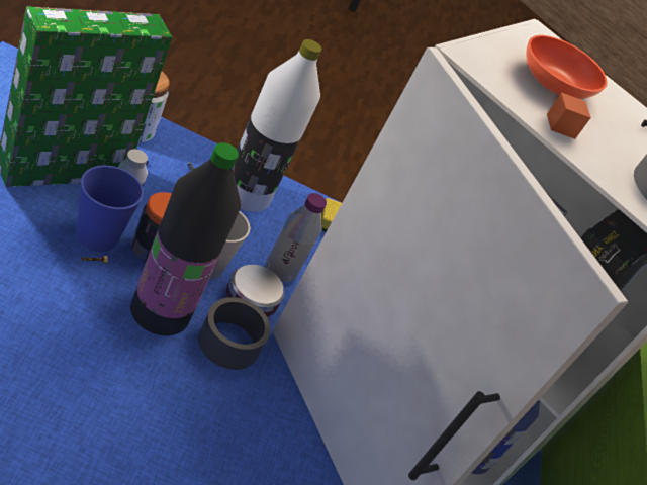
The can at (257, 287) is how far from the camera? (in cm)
136.2
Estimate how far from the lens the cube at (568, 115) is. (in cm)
98.3
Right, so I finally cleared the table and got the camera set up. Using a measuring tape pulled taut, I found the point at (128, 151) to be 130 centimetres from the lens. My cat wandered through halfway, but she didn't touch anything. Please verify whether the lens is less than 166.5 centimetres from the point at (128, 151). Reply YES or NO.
YES
